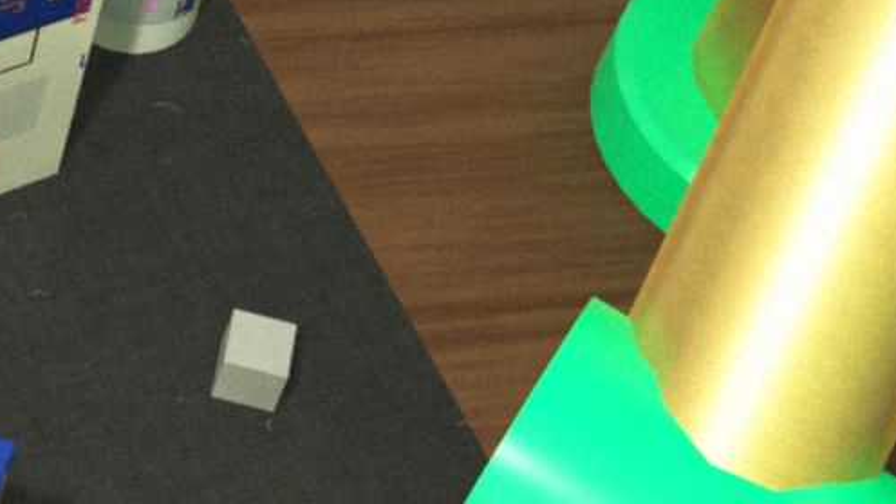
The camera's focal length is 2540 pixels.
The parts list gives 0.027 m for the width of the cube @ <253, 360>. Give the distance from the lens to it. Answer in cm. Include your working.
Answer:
Physical size = 2.7 cm (from the question)
Opposite edges: (221, 352), (287, 368)
Size in pixels = √((287 − 221)² + (368 − 352)²) = 68 px
Distance = focal length × physical size / size in pixels = 2540 × 2.7 / 68 = 100.9 cm
